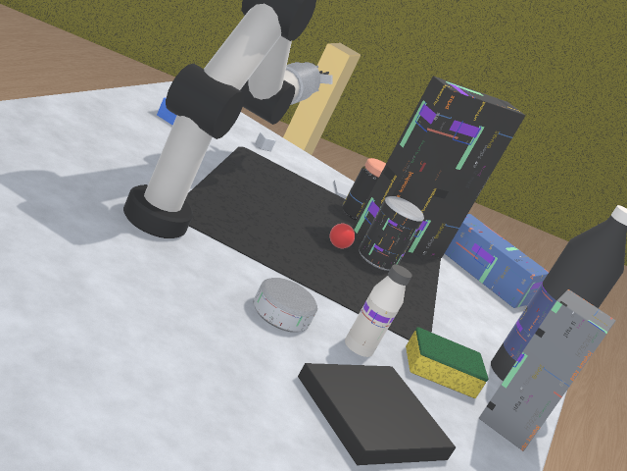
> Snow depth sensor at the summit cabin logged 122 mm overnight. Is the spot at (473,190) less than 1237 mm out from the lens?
no
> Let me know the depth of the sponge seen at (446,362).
about 1208 mm
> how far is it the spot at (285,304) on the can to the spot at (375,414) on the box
about 200 mm
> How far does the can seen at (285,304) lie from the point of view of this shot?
about 1151 mm
